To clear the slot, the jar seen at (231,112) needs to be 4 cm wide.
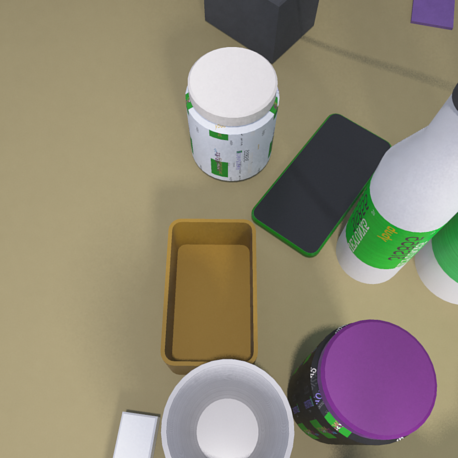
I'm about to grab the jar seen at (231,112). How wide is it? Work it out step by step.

Distance ≈ 40.2 cm
Edges: (187, 114), (276, 114)
Apparent span = 276 - 187 = 89 px
Focal length ≈ 480 px
True span = distance · apparent span / focal length = 40.2 · 89 / 480 = 7.5 cm
